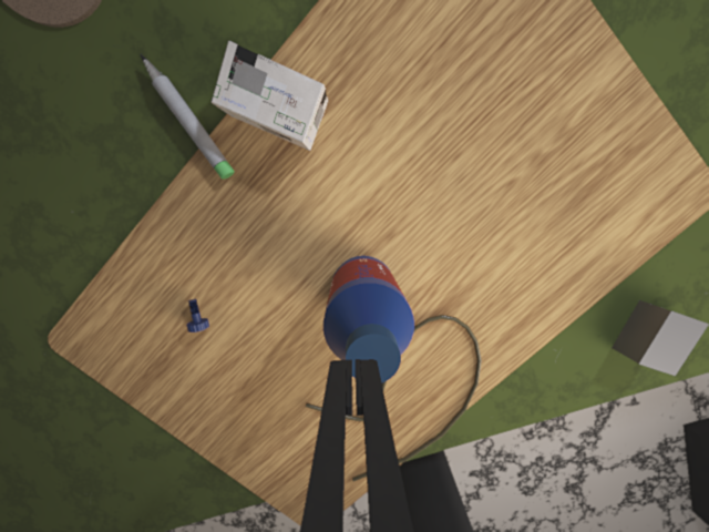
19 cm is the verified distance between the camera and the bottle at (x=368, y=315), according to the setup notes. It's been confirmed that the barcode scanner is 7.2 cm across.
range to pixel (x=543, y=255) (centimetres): 31
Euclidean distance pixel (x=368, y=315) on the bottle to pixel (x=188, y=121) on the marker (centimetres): 24
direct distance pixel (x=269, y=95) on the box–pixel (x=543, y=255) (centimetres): 31
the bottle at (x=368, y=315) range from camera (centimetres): 19
